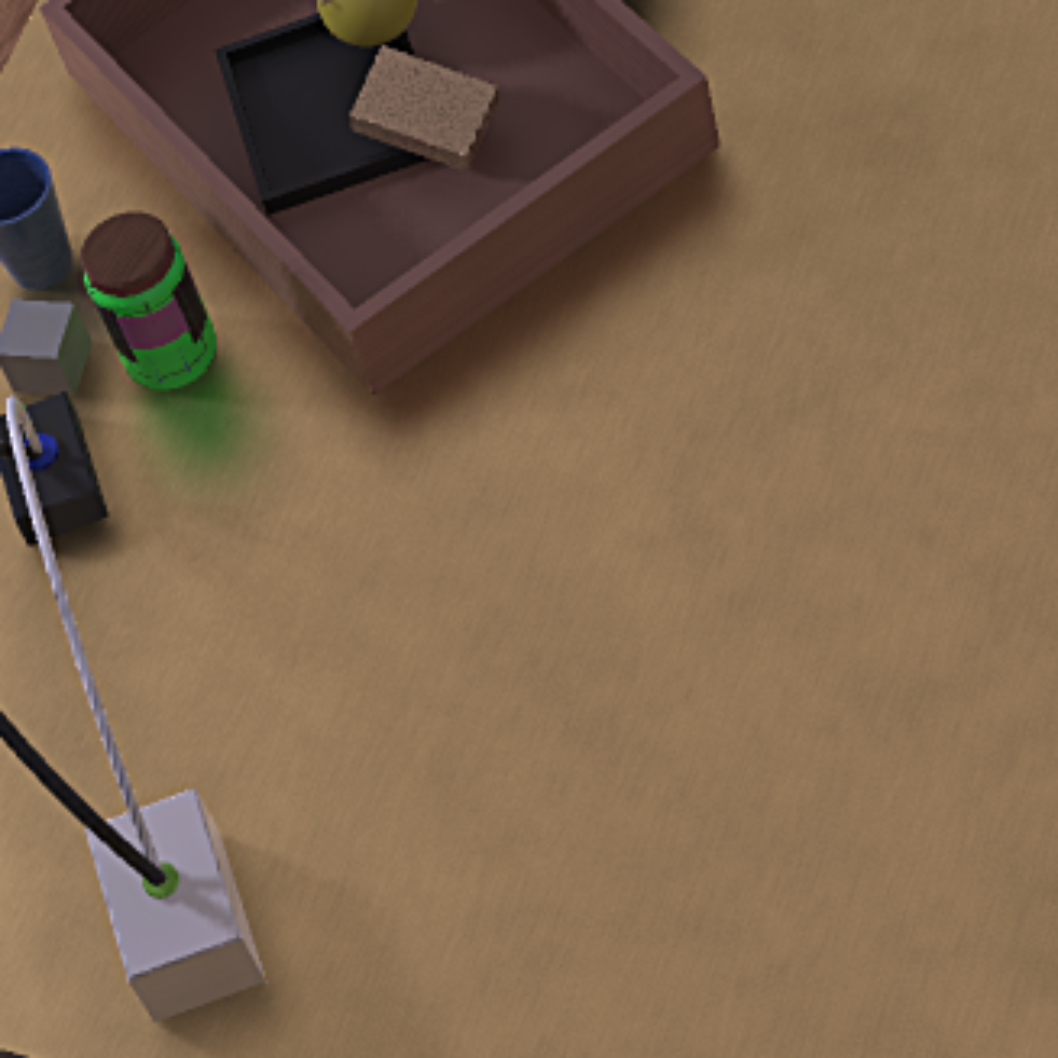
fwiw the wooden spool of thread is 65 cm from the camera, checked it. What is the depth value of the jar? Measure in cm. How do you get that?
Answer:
Real span ≈ 12.9 cm
Opposite edges: (110, 217), (185, 382)
Apparent span = √((185 − 110)² + (382 − 217)²) = 181 px
Focal length ≈ 3450 px
Depth = focal length × real span ÷ apparent span = 3450 × 12.9 ÷ 181 = 245.9 cm
